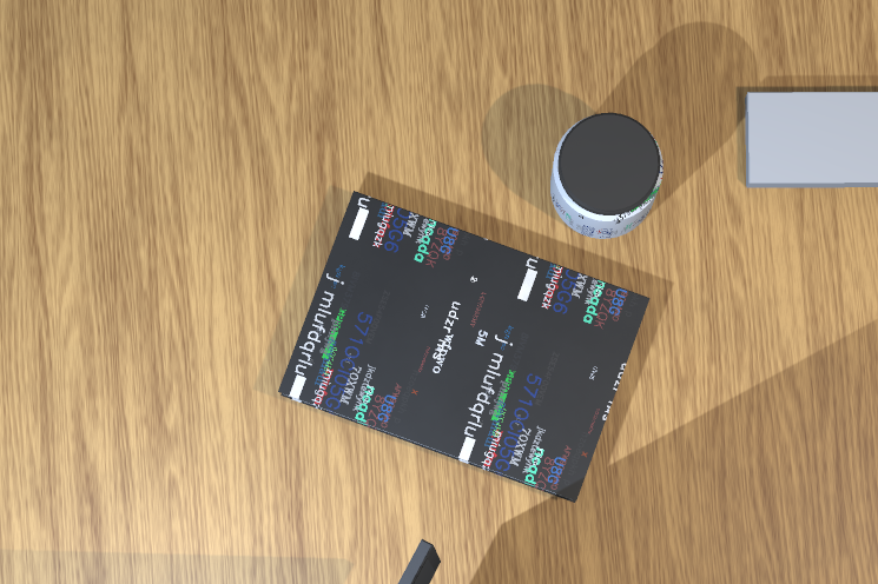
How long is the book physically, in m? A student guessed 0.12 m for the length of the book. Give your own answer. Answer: 0.25 m
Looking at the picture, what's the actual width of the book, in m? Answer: 0.17 m
